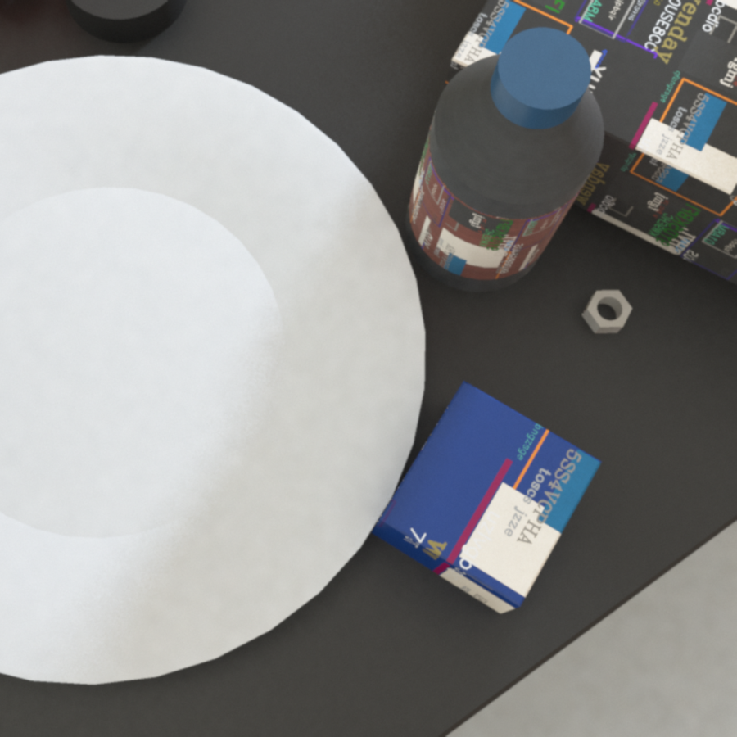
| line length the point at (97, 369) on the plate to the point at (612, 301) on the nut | 21.7 cm. |
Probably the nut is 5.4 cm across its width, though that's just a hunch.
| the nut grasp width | 1.7 cm. |
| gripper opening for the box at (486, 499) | 5.8 cm. |
